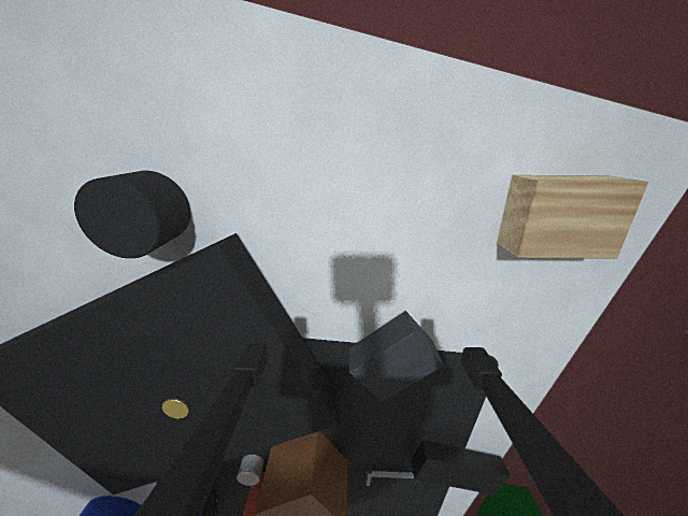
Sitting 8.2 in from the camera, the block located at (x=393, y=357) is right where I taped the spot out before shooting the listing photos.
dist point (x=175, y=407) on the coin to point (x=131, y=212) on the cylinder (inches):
6.2
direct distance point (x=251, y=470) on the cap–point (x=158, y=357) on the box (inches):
6.4
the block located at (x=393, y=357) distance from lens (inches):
8.2
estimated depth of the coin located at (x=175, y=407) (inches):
9
